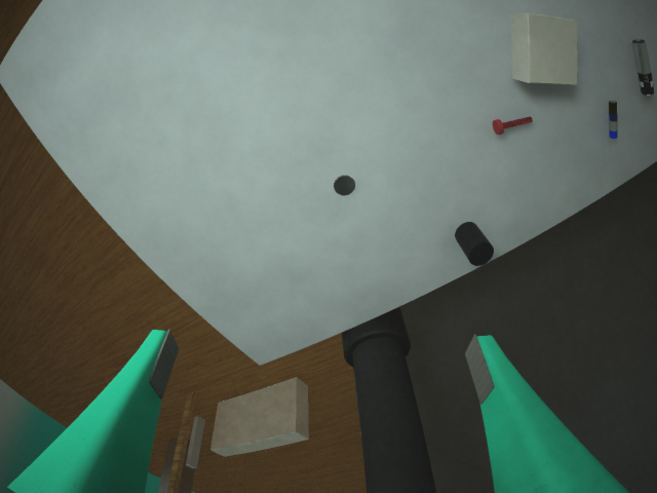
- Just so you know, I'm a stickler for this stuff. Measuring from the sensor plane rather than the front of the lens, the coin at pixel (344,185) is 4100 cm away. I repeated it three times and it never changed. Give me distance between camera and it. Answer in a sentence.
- 4100 cm can't be right. It looks like about 31.1 cm.
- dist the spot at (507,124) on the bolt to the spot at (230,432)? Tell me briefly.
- Estimated: 226.9 cm.
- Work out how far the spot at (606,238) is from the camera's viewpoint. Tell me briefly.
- Roughly 63.5 cm from the viewpoint.
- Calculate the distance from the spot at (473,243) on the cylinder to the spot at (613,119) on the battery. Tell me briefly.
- Somewhere around 22.9 cm.
